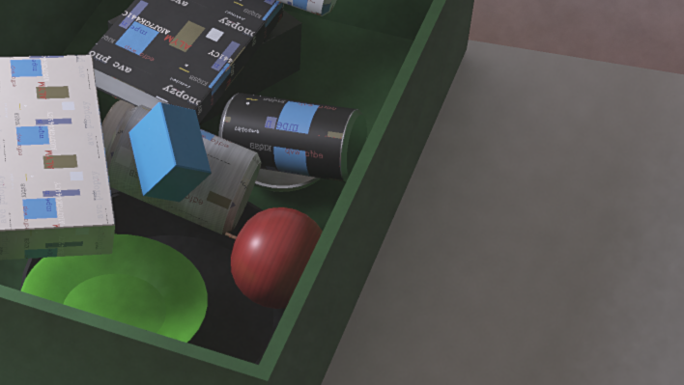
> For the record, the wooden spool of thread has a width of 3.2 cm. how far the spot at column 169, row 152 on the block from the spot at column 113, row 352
About 18.4 cm
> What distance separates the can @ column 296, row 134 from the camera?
About 120.4 cm
